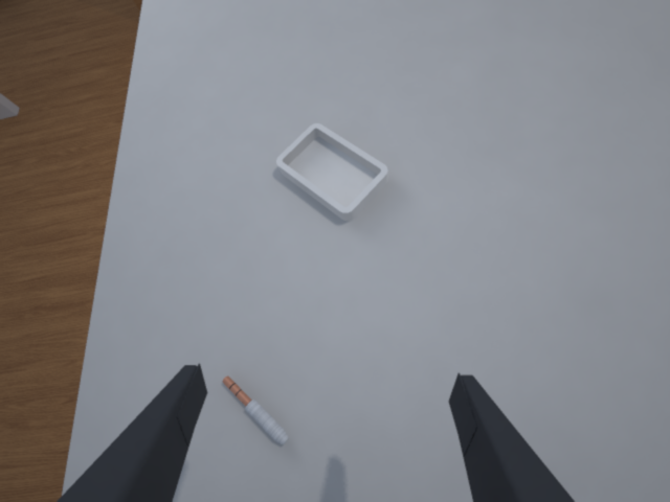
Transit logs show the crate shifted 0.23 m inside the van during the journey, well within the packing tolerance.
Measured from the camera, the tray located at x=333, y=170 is 0.343 m away.
